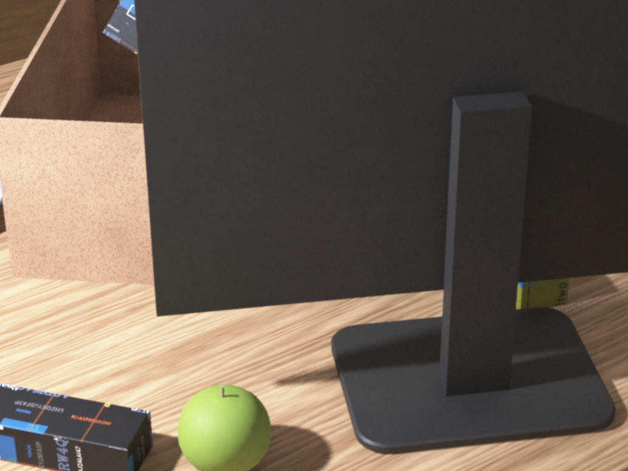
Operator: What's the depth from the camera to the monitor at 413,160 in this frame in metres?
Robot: The depth is 1.201 meters.
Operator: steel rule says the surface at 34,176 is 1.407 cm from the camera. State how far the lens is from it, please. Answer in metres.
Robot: About 1.407 meters, going by the photo. Is 1.407 cm a typo?
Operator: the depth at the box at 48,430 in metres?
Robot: 1.22 meters, roughly.
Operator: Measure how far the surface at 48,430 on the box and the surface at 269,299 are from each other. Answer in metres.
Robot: Somewhere around 0.203 meters.
